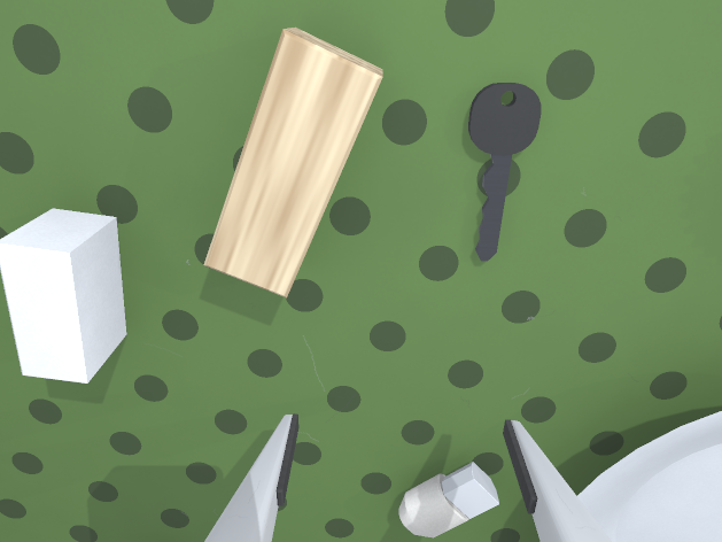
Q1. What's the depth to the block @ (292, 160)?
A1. The camera is 125 millimetres from the block @ (292, 160).

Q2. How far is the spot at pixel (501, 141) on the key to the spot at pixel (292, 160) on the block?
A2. They're about 57 millimetres apart.

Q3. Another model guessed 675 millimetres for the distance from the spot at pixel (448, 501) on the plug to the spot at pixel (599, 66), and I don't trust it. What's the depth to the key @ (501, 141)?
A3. 139 millimetres from the camera.

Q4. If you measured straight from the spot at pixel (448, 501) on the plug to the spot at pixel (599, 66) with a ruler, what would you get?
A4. Somewhere around 152 millimetres.

